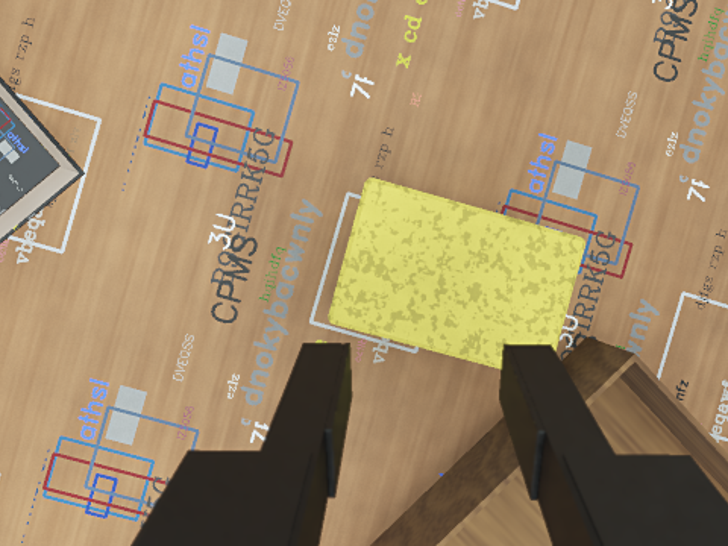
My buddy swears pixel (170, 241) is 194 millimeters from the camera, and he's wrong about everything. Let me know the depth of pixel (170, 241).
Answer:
~252 millimeters
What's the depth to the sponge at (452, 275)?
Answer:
~214 millimeters
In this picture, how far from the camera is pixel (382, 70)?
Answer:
~248 millimeters
